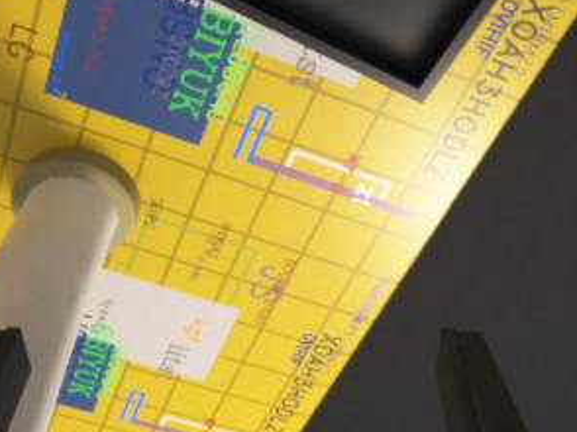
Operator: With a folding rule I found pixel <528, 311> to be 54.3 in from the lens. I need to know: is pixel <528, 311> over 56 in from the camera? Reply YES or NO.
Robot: NO
